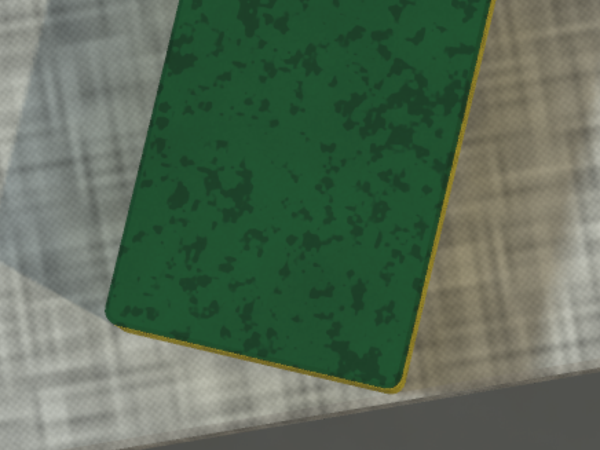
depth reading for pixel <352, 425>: 7.1 ft
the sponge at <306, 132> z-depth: 4 ft
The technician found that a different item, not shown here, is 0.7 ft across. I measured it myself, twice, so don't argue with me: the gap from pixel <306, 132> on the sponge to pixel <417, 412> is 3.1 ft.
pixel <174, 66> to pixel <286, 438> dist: 3.1 ft
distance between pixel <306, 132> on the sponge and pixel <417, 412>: 3.1 ft
